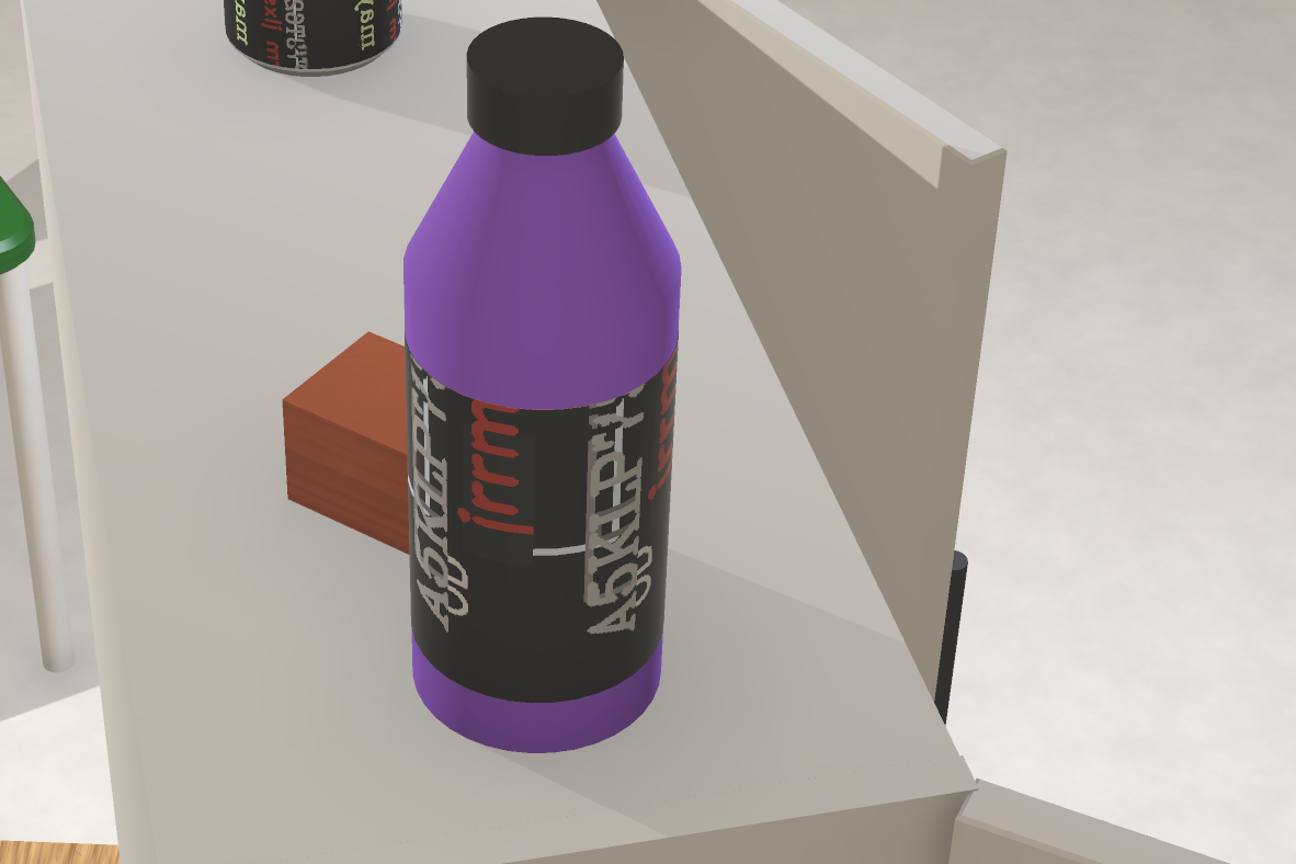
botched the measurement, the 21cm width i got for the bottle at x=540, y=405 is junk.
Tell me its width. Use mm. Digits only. 55
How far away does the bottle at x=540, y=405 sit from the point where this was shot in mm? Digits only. 550
